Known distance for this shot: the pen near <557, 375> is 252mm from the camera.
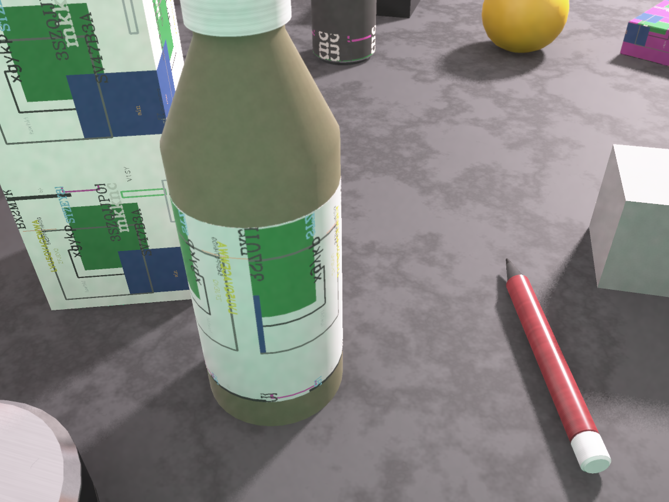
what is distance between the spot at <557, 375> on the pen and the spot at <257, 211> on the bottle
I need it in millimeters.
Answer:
144mm.
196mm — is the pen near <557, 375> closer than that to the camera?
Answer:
No.
